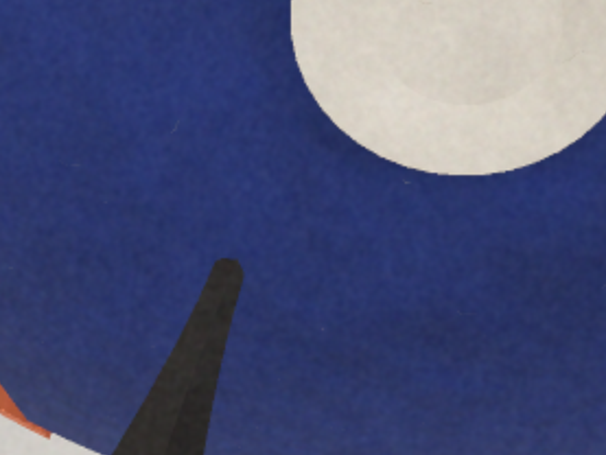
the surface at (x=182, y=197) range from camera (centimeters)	29.9
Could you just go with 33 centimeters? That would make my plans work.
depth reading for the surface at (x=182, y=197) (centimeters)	29.9
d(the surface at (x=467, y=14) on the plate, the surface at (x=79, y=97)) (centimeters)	21.2
